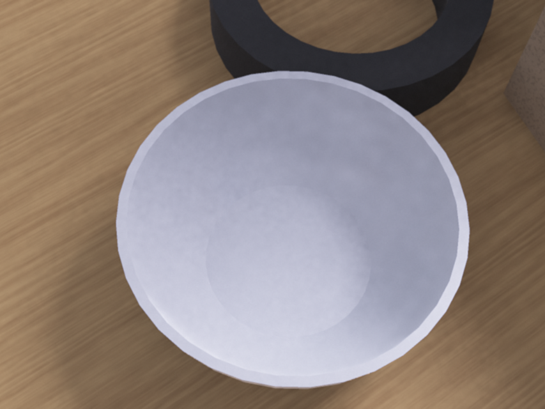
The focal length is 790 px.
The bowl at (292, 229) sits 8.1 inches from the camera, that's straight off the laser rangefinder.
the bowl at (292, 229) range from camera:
8.1 inches
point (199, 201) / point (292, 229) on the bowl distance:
1 inch
